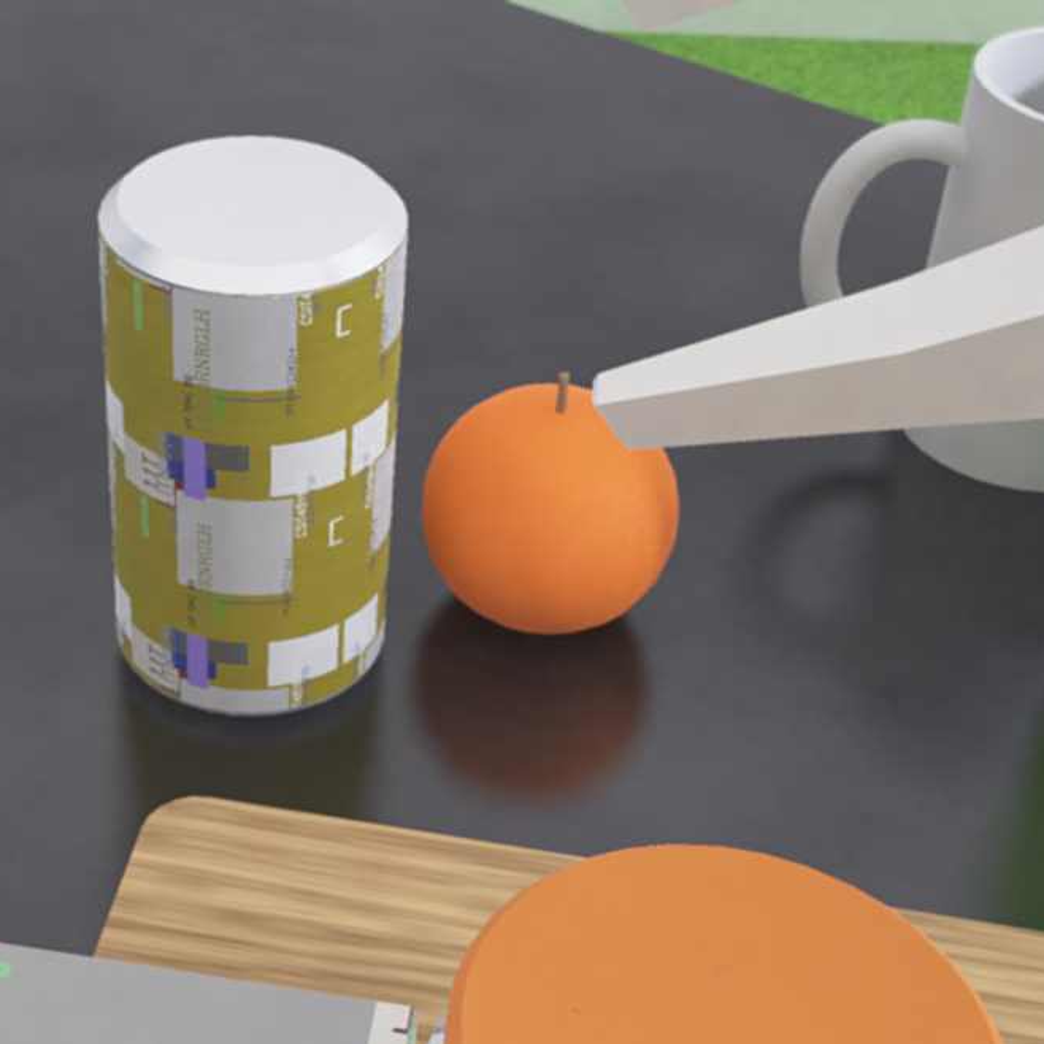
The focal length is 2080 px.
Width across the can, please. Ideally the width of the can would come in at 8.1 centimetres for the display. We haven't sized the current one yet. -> About 6.4 centimetres.
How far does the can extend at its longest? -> About 13.3 centimetres.
